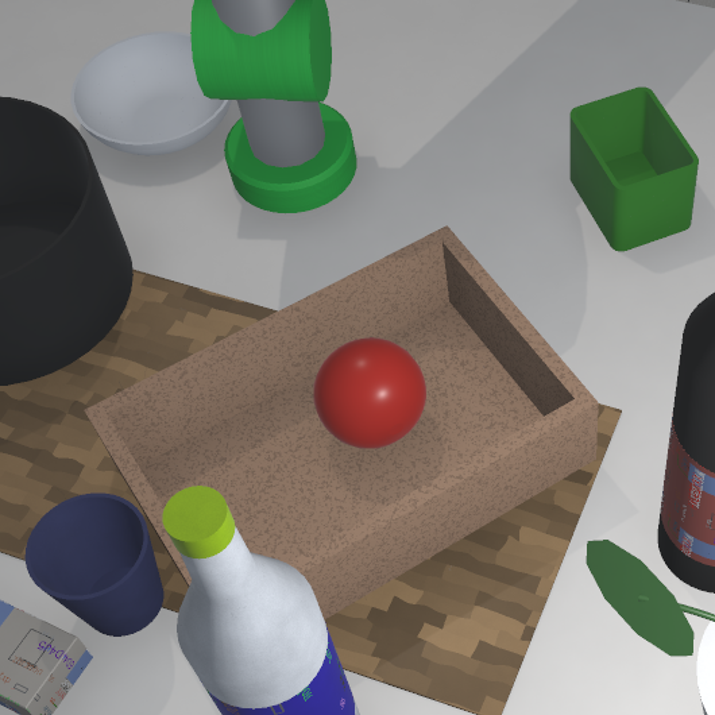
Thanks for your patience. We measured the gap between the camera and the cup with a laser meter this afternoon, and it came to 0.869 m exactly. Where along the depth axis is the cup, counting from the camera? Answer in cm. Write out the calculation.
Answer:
Distance = 86.9 cm (given)
So the depth is 86.9 cm.
